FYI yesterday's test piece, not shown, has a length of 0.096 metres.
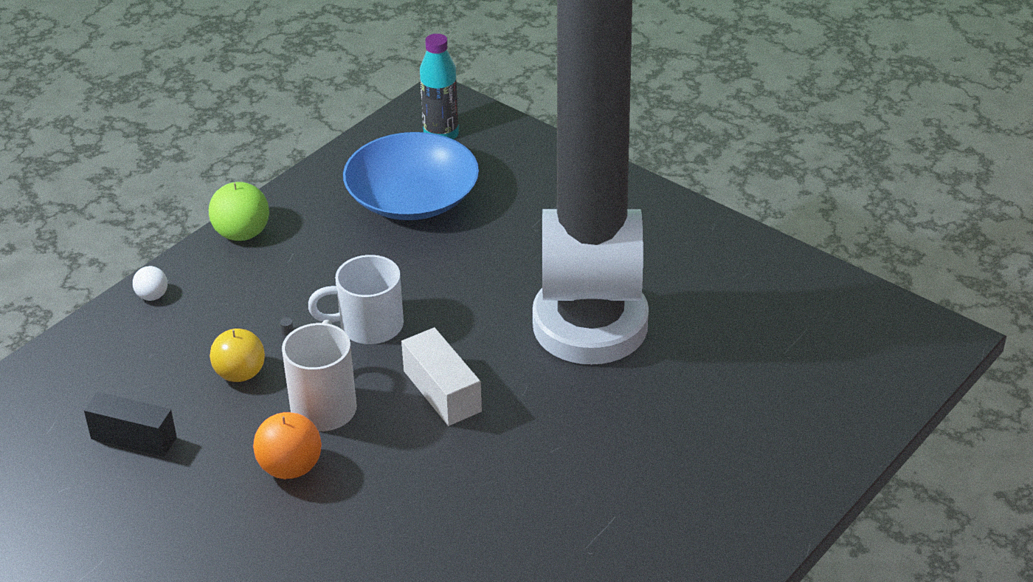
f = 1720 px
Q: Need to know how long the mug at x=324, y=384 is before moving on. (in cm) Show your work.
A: Distance ≈ 198.9 cm
Edges: (312, 324), (327, 430)
Span in the image = sqrt((327 - 312)^2 + (430 - 324)^2) = 107 px
Actual span = distance * span in the image / focal length = 198.9 * 107 / 1720 = 12.4 cm
